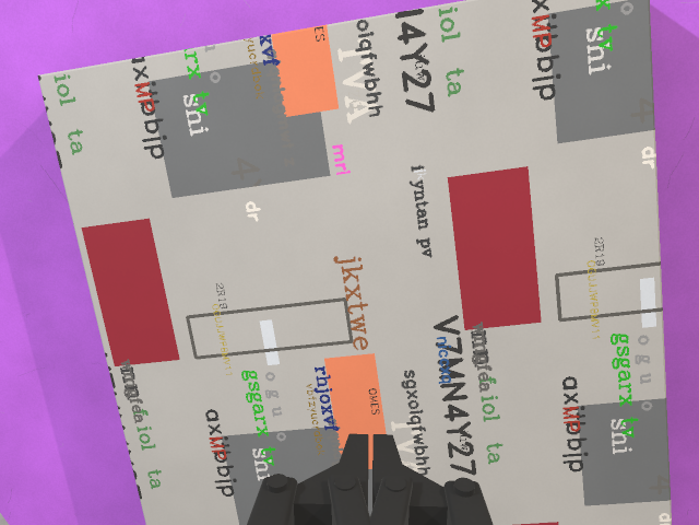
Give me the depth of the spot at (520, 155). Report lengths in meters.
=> 0.225
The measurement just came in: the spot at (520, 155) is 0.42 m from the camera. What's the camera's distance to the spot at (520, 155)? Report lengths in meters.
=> 0.42
